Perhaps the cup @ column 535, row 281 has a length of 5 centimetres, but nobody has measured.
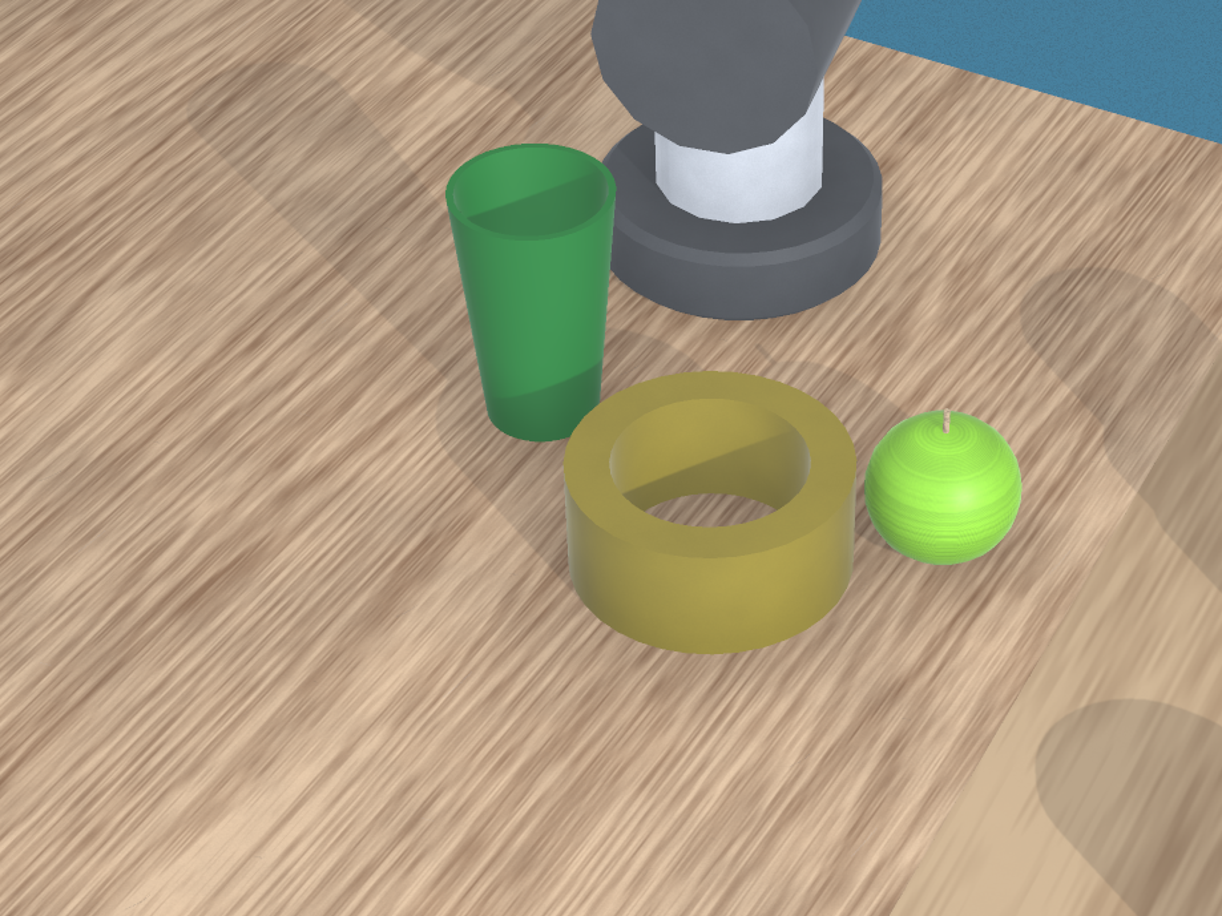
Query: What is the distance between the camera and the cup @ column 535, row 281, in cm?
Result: 116.8
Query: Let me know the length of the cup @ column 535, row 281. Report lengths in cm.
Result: 11.9
